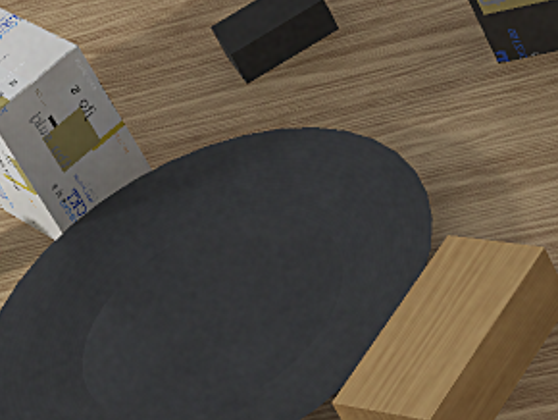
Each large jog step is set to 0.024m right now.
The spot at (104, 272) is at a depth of 1.4m.
